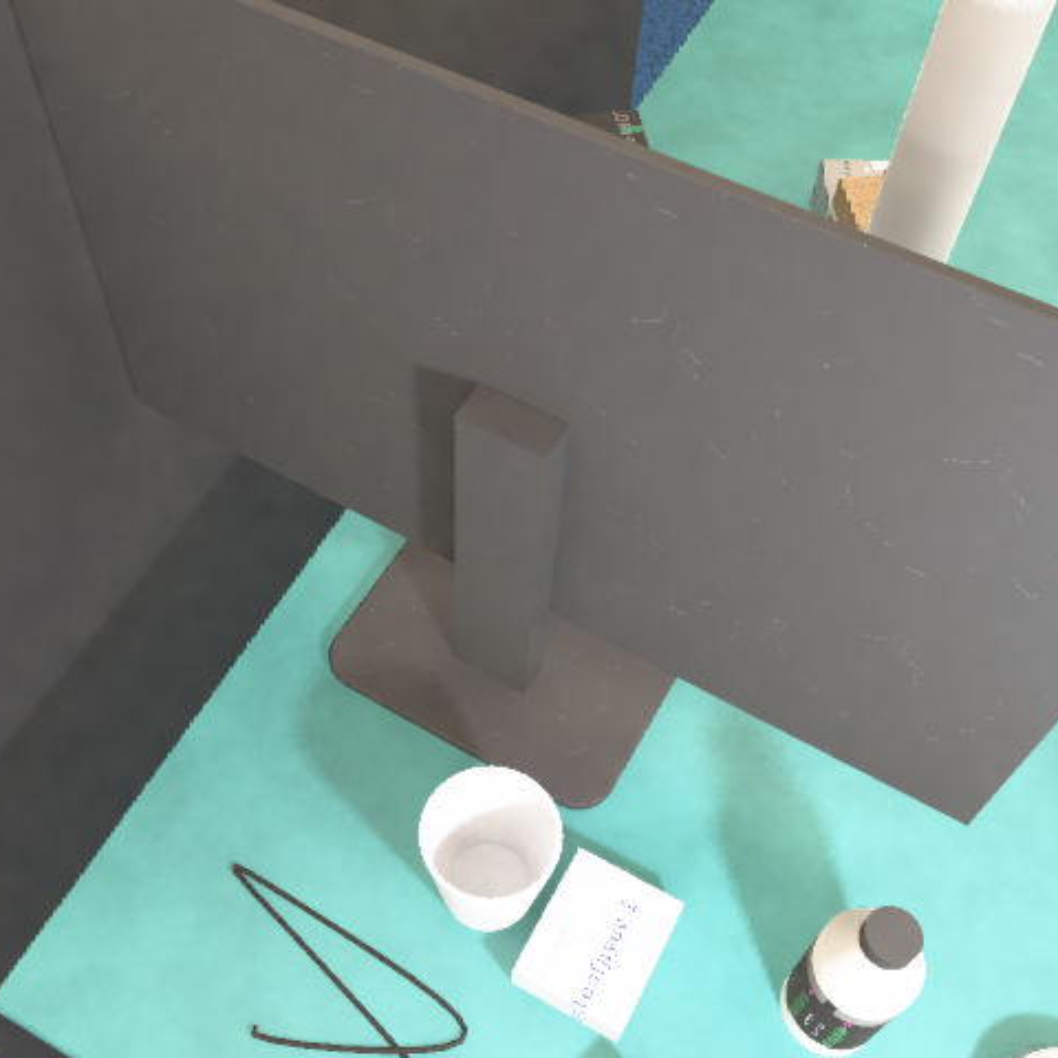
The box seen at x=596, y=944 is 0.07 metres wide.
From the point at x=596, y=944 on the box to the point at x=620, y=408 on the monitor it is 0.33 metres.
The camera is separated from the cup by 0.84 metres.
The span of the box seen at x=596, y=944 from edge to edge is 0.07 metres.
